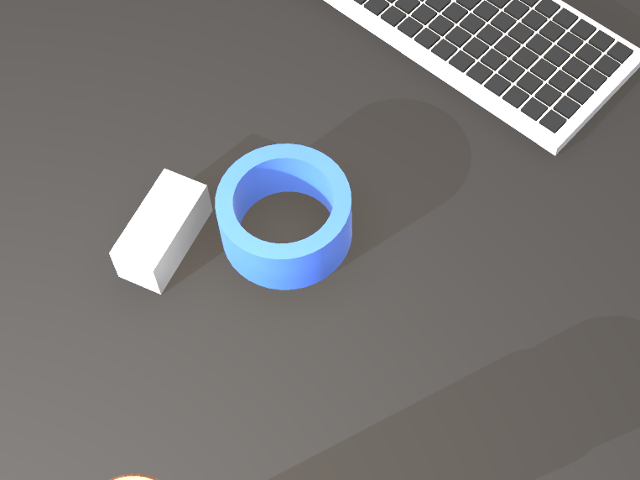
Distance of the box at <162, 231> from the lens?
85.5 centimetres
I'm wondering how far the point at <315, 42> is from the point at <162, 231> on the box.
24.3 centimetres
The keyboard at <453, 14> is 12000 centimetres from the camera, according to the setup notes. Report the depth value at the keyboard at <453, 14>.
12000 centimetres can't be right. It looks like about 97.8 centimetres.
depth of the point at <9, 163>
93.8 centimetres
